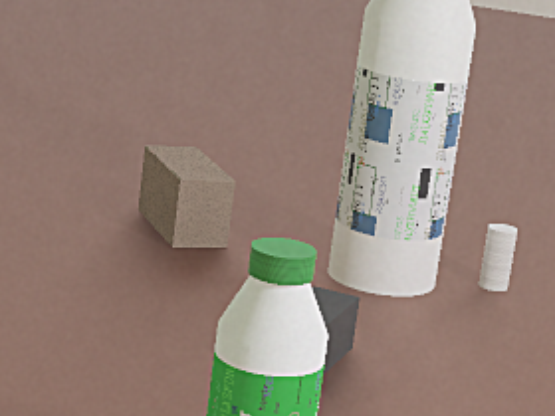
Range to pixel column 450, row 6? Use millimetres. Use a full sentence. The range from the camera to pixel column 450, row 6 is 1064 mm.
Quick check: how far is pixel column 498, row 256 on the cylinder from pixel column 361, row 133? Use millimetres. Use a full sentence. The straight-line distance between pixel column 498, row 256 on the cylinder and pixel column 361, row 133 is 138 mm.
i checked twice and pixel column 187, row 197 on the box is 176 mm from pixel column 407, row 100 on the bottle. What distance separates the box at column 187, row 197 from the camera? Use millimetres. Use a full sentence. In camera coordinates, the box at column 187, row 197 has a depth of 1142 mm.
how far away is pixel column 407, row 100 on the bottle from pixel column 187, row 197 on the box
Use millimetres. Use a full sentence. Taking depth into account, pixel column 187, row 197 on the box and pixel column 407, row 100 on the bottle are 176 mm apart.
